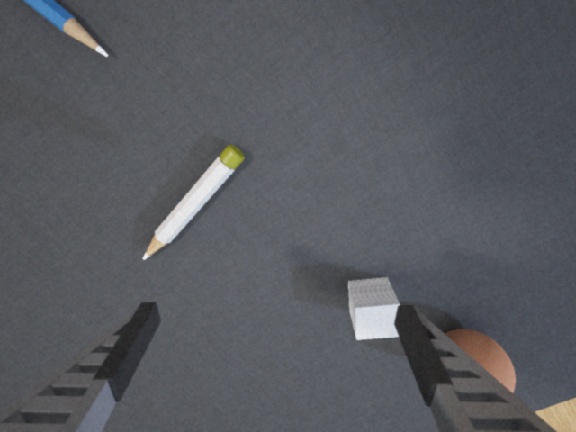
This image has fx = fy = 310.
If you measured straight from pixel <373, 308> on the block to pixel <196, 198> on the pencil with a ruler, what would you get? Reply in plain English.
It's about 11.2 centimeters.
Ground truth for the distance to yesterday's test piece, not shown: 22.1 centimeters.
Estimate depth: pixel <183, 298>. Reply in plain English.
Close to 19.7 centimeters.
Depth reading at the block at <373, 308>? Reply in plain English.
It's about 16.8 centimeters away.
